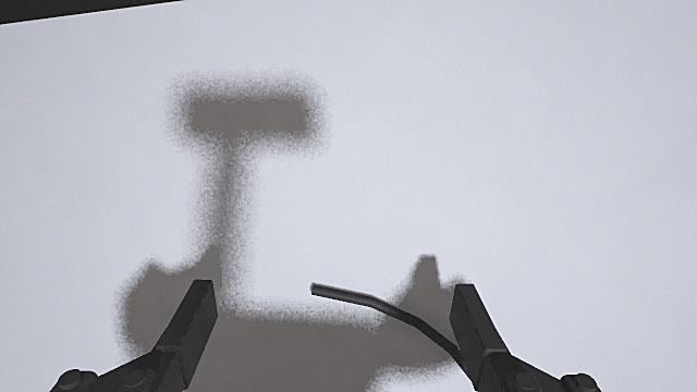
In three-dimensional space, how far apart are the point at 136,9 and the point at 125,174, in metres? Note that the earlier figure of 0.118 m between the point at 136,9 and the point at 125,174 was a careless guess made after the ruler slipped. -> 0.087 m
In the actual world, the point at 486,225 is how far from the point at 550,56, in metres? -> 0.084 m
